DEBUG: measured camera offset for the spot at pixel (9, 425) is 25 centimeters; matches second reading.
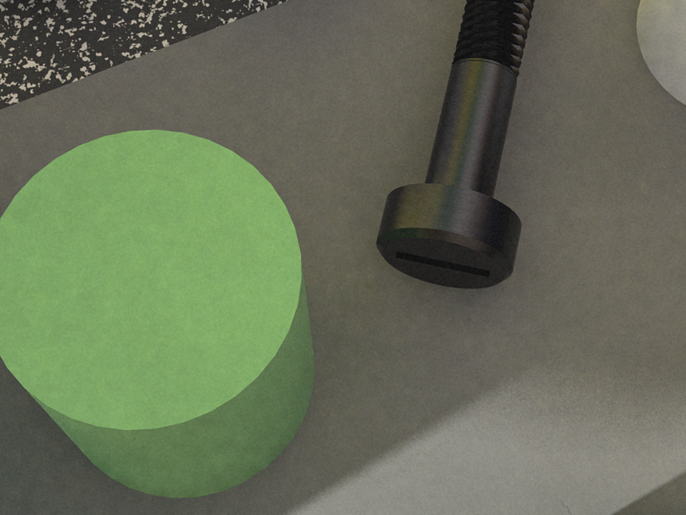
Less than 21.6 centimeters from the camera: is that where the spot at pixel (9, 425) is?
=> Nope.
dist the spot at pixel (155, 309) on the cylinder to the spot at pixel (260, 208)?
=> 2.3 centimeters.
